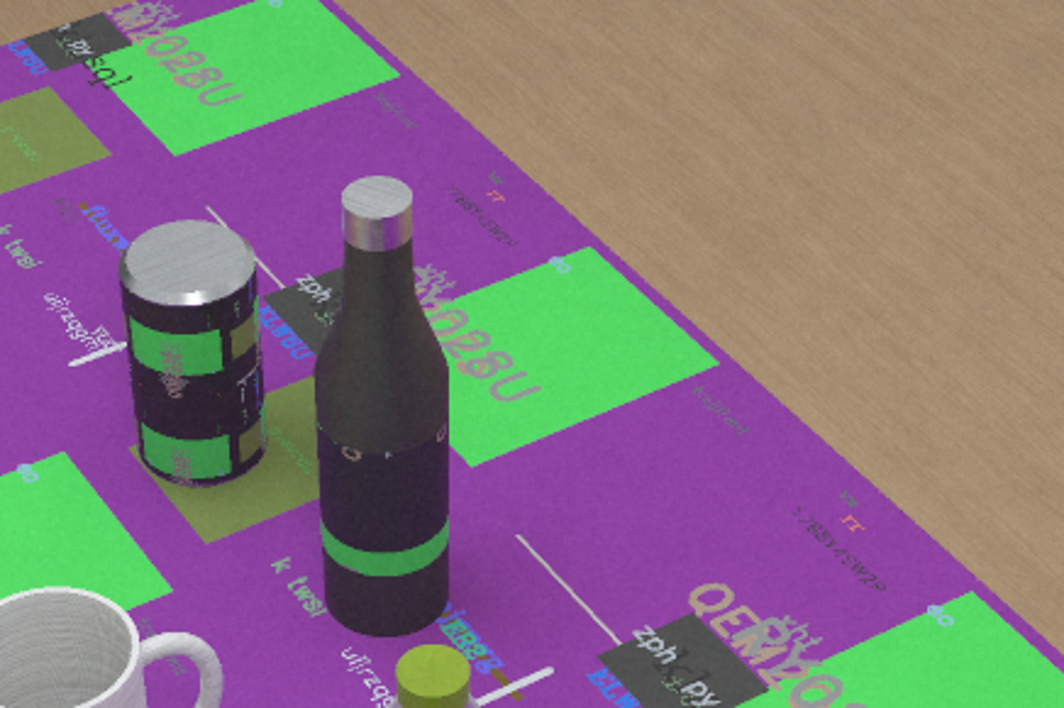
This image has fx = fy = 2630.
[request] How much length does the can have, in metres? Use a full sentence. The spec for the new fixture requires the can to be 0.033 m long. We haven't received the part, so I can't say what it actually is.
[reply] Along its longest axis, the can measures 0.133 m.
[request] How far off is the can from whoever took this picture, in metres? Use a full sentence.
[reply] Measured from the camera, the can is 1.26 m away.
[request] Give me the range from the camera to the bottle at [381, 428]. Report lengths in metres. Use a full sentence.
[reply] The distance between the lens and the bottle at [381, 428] is 1.153 m.
